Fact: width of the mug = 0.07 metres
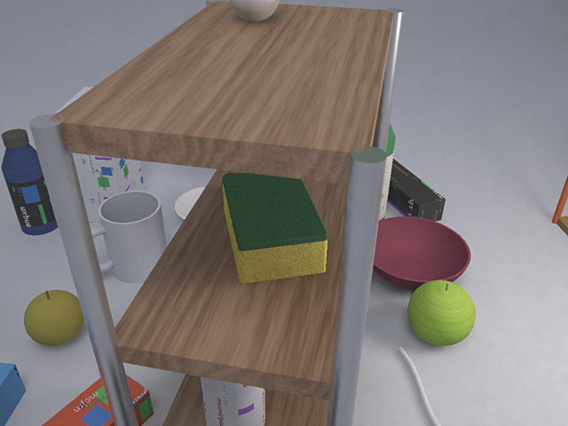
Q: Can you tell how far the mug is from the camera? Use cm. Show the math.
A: Actual size = 7.0 cm (from the question)
Edge pixels: (104, 241), (164, 232)
Size in pixels = √((164 - 104)² + (241 - 232)²) = 61 px
Focal length ≈ 530 px
Distance = focal length × actual size / size in pixels = 530 × 7.0 / 61 = 60.8 cm
